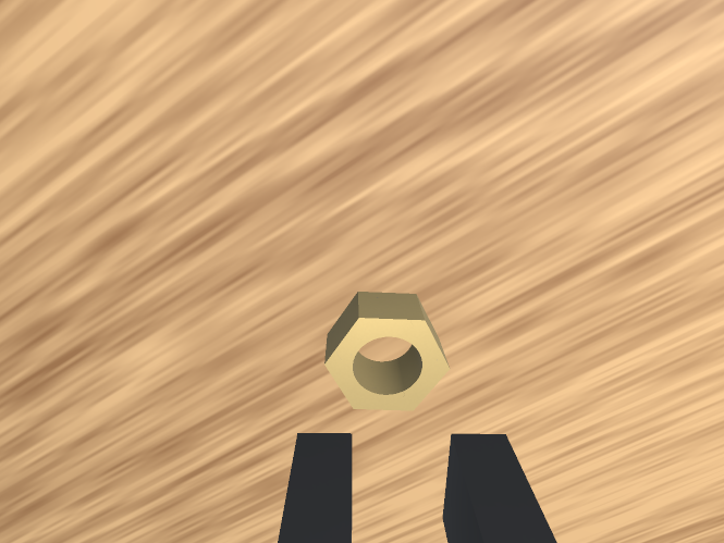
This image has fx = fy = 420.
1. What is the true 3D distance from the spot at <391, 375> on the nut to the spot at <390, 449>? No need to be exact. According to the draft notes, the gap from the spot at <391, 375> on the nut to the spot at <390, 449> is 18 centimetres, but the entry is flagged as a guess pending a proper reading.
4 centimetres
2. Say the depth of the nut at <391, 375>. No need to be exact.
14 centimetres
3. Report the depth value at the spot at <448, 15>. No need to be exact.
10 centimetres
